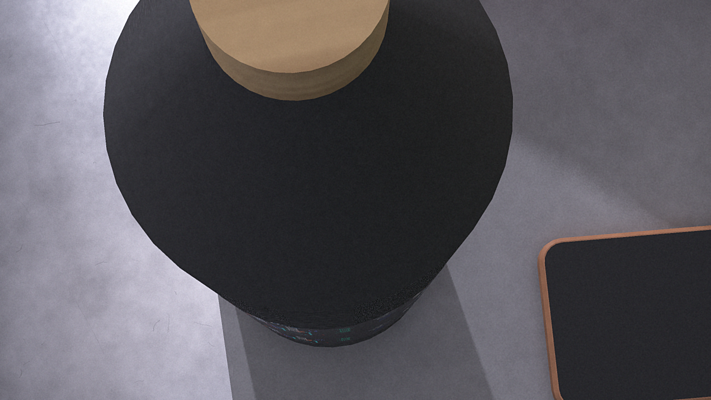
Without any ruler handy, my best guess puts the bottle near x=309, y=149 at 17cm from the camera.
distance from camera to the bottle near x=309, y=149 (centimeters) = 19
